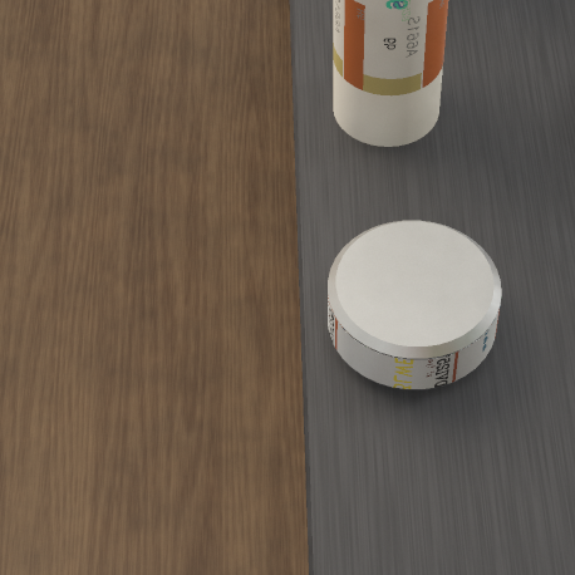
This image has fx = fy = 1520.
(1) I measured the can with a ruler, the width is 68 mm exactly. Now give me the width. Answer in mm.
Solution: 68 mm
